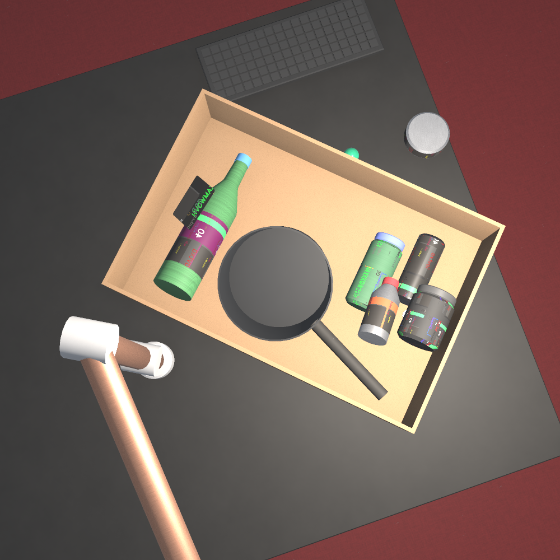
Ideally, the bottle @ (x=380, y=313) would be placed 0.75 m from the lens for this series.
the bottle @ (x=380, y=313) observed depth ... 1.21 m
